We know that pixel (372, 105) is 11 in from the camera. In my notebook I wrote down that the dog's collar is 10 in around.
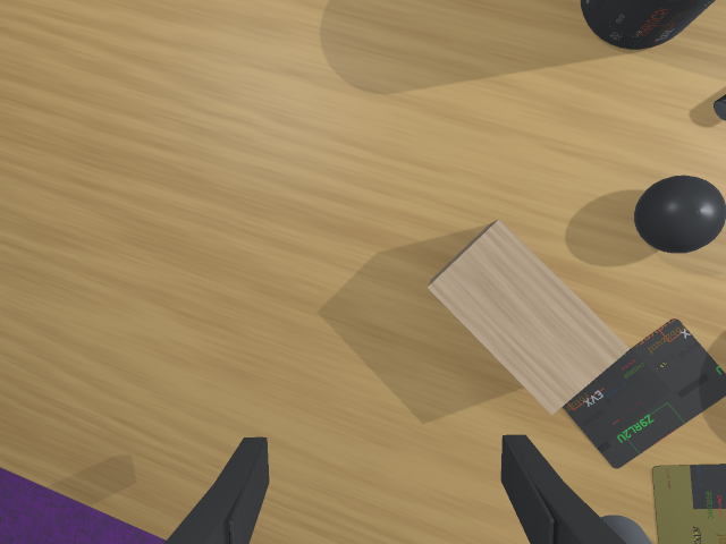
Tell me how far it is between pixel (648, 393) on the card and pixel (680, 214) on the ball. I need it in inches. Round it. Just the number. 4
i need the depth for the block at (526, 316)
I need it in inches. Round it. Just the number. 9
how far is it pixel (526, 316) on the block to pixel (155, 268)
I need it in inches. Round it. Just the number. 9
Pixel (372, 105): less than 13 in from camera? yes
